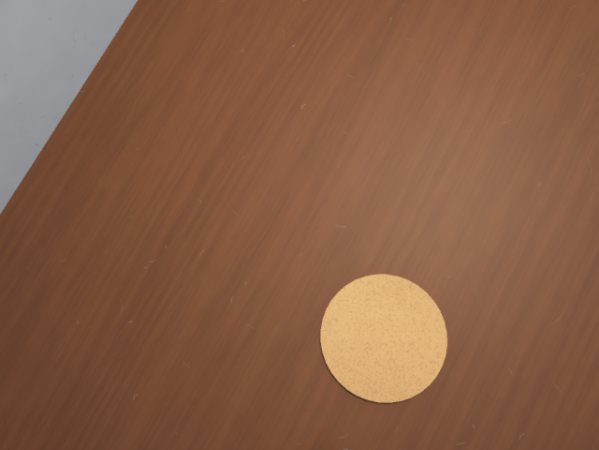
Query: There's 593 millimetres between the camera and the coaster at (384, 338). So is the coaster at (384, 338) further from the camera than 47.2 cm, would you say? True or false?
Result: true
